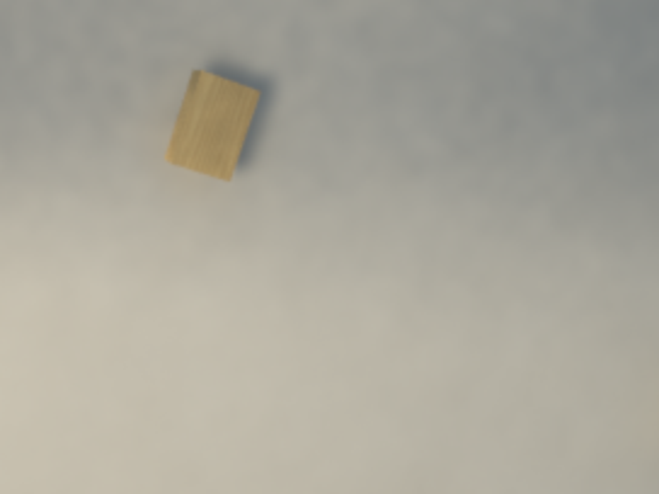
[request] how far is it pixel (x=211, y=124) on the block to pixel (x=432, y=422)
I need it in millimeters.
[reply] 213 mm
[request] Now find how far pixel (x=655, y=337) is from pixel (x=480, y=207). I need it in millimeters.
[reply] 150 mm
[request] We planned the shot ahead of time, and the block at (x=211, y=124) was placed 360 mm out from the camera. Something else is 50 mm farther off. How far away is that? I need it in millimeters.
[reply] 410 mm
